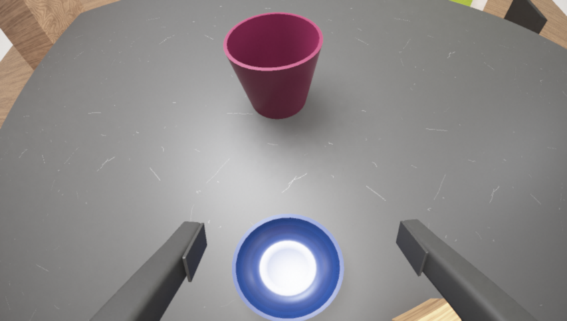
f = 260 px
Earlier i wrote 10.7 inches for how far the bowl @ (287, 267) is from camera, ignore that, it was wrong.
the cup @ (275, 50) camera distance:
10.2 inches
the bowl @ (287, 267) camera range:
7.7 inches
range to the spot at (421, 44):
12.6 inches
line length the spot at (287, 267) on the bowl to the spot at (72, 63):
20.2 inches
